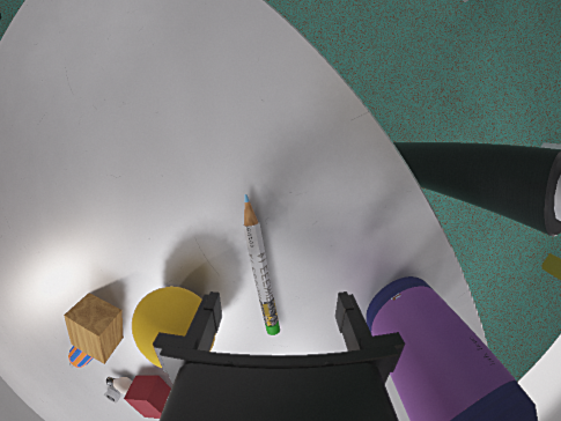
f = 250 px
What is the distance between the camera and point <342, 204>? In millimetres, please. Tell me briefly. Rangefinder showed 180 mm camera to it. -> I'll go with the given 180 millimeters.
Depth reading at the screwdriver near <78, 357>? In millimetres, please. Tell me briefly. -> Depth: 196 millimeters.
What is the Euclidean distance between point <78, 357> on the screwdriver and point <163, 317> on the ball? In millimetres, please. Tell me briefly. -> I get 217 millimeters.
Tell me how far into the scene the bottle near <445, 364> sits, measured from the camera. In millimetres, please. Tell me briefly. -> The camera is 101 millimeters from the bottle near <445, 364>.
